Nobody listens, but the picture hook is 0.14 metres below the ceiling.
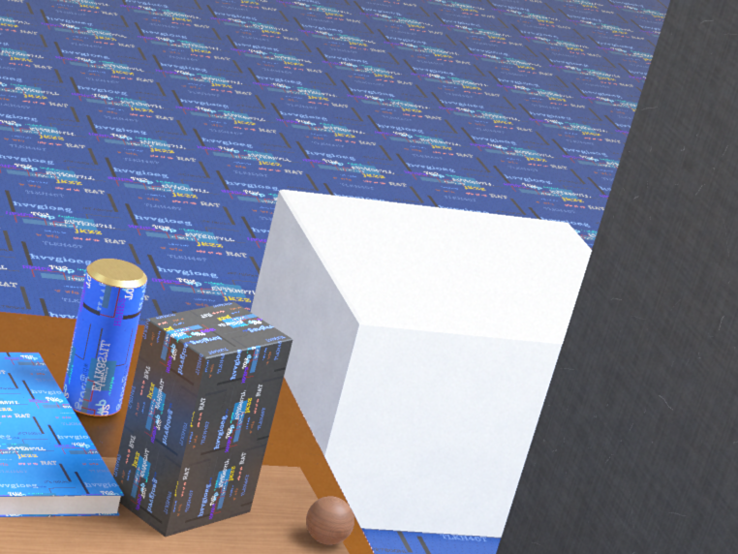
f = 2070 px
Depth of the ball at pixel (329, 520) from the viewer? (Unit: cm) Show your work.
Actual size ≈ 3.9 cm
Edges: (313, 503), (347, 537)
Apparent size = sqrt((347 - 313)^2 + (537 - 503)^2) = 48 px
Distance from the camera = focal length * actual size / apparent size = 2070 * 3.9 / 48 = 168.2 cm
